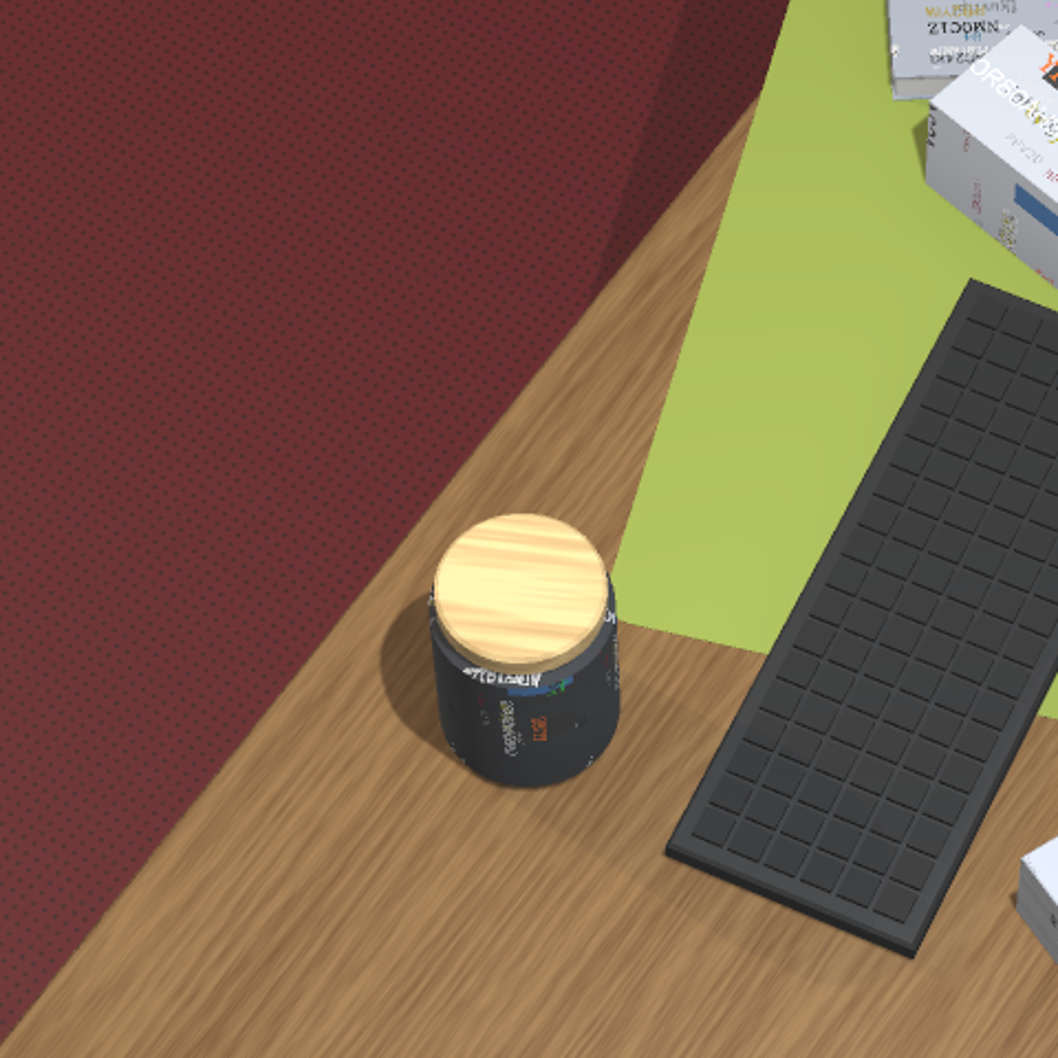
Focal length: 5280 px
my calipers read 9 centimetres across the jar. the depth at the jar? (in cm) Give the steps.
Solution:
Real size = 9.0 cm (your figure)
Edges: (432, 654), (615, 646)
Size in pixels = sqrt((615 - 432)^2 + (654 - 646)^2) = 183 px
Distance from the camera = focal length * real size / size in pixels = 5280 * 9.0 / 183 = 259.7 cm
